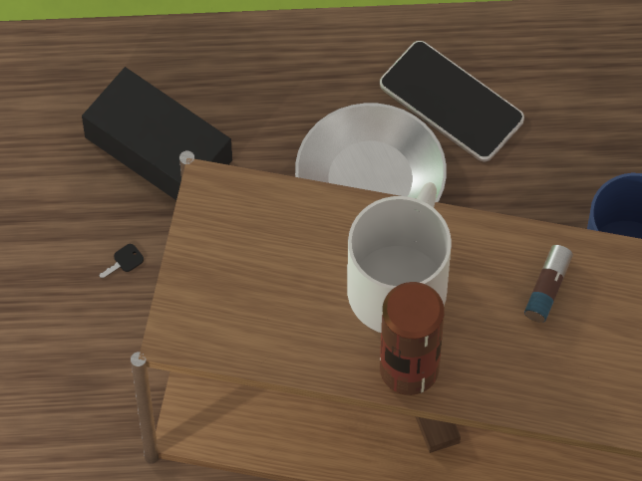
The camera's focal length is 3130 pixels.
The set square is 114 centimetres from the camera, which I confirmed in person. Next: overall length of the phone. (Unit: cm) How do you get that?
Distance from the camera ≈ 315.6 cm
Edge pixels: (397, 61), (506, 140)
Apparent size = √((506 - 397)² + (140 - 61)²) = 135 px
Actual size = distance from the camera × apparent size / focal length = 315.6 × 135 / 3130 = 13.6 cm
